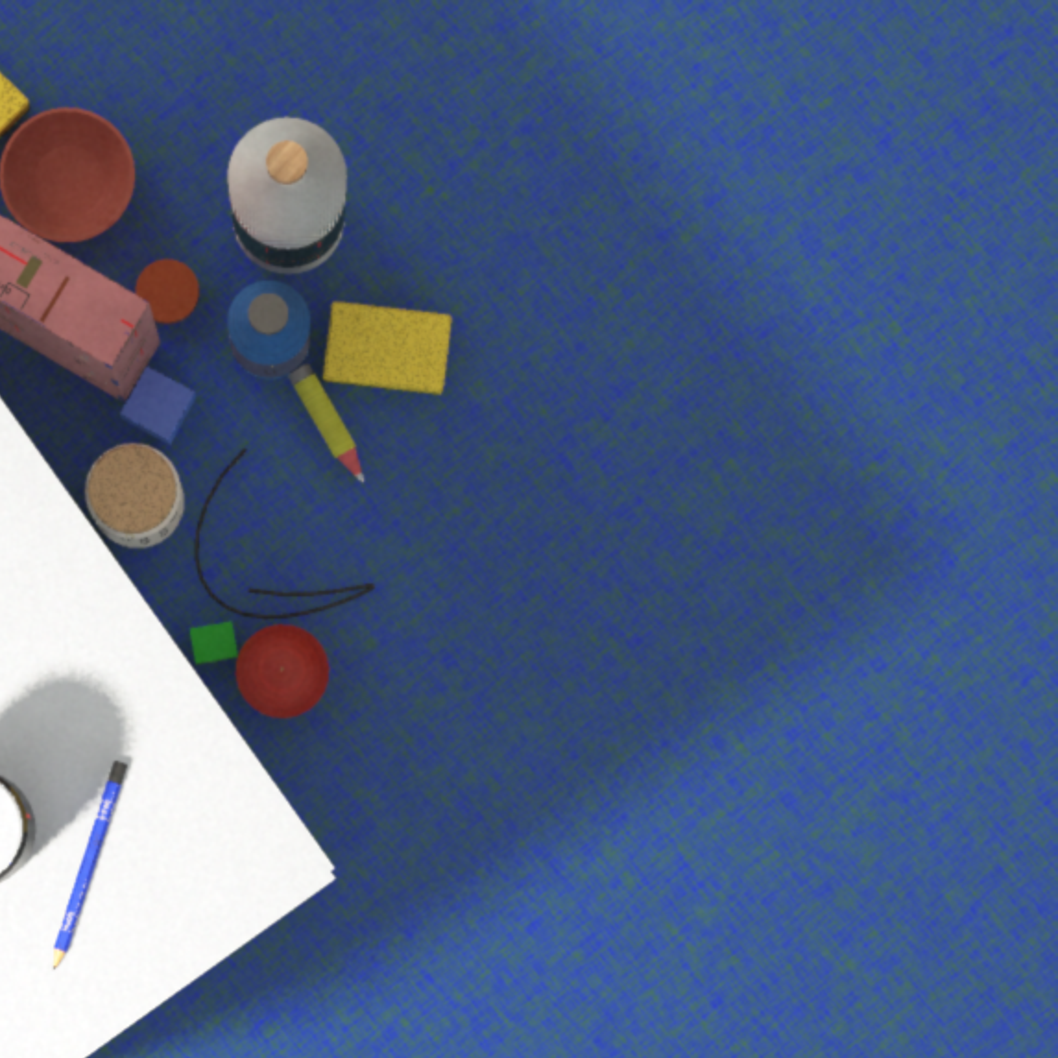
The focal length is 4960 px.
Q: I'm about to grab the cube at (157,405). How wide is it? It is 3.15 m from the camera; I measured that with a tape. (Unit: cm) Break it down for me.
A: Distance ≈ 315.0 cm (from the question)
Opposite edges: (133, 392), (184, 419)
Span in the image = √((184 - 133)² + (419 - 392)²) = 58 px
Actual span = distance × span in the image / focal length = 315.0 × 58 / 4960 = 3.7 cm
